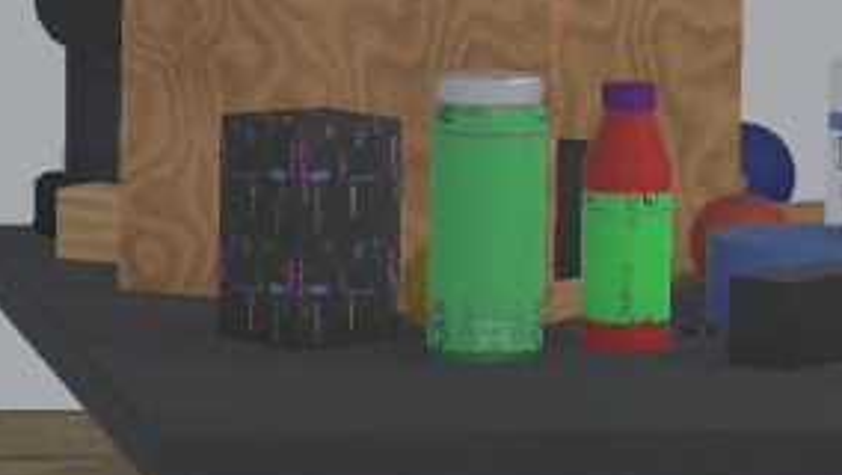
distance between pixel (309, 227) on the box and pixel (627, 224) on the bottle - 0.6 feet
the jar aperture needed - 0.2 feet
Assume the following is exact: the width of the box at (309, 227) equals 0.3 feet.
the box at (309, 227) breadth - 0.3 feet
